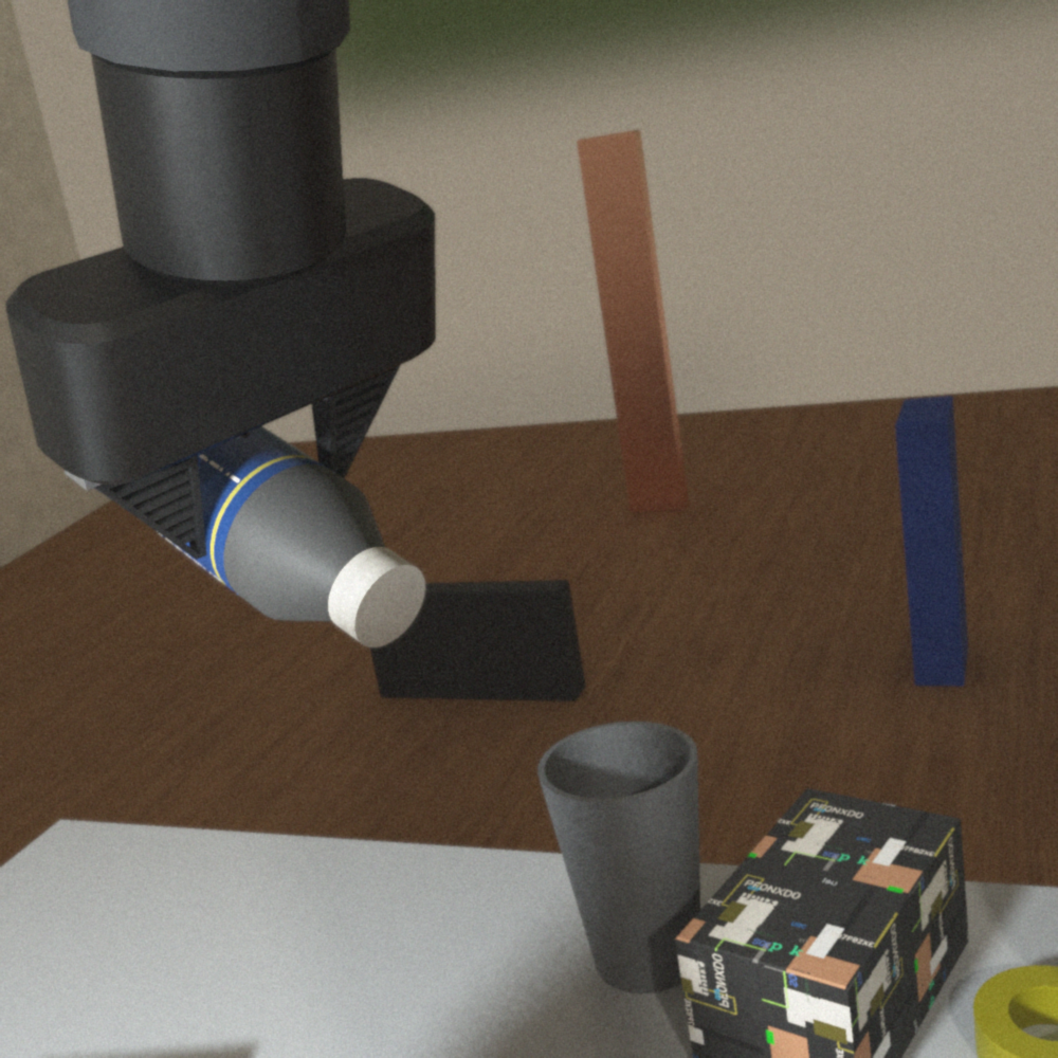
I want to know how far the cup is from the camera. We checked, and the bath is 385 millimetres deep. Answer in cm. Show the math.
Actual size: about 6.1 cm
Endpoints: (563, 859), (698, 856)
Size in the image = sqrt((698 - 563)^2 + (859 - 856)^2) = 135 px
Focal length: about 1250 px
Depth = focal length * actual size / size in the image = 1250 * 6.1 / 135 = 56.5 cm
